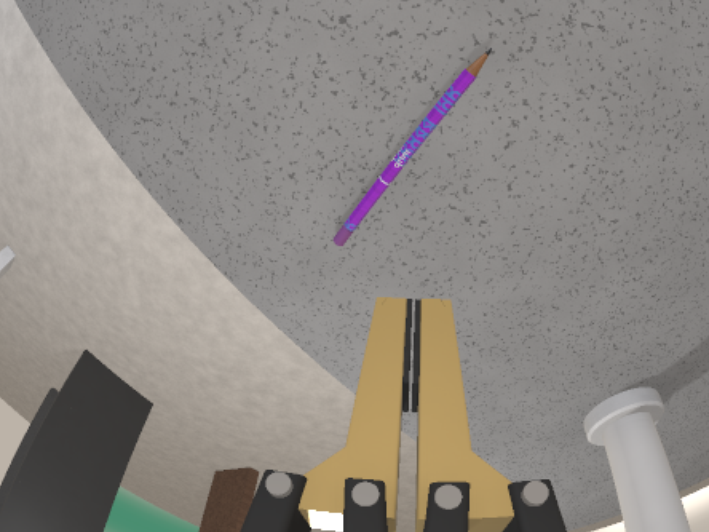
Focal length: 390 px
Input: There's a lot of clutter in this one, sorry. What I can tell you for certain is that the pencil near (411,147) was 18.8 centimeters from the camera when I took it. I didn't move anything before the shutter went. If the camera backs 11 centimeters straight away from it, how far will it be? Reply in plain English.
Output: That comes to 29.8 centimeters.
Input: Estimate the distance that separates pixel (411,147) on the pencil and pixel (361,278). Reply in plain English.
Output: The 3D distance between pixel (411,147) on the pencil and pixel (361,278) comes to 9.6 centimeters.
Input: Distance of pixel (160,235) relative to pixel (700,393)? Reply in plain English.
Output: The segment joining pixel (700,393) and pixel (160,235) has a length of 126 centimeters.
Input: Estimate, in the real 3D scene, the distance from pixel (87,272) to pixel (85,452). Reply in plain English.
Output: Measured point to point, pixel (87,272) and pixel (85,452) are 82.4 centimeters apart.
